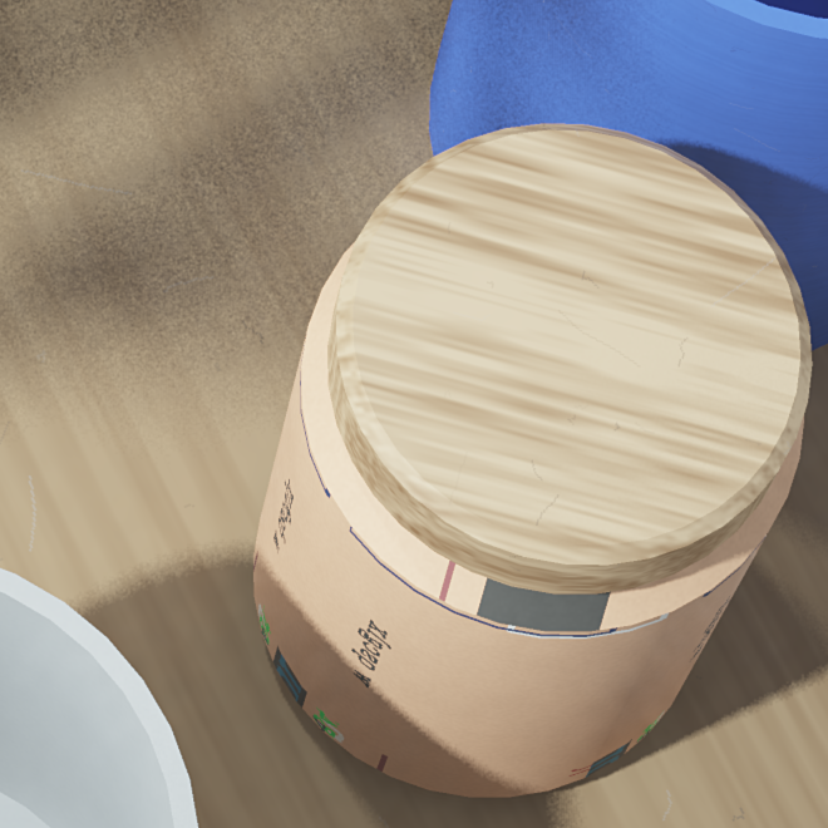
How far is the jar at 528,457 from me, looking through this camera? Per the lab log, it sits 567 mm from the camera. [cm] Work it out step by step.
Distance = 56.7 cm (given)
So the depth is 56.7 cm.
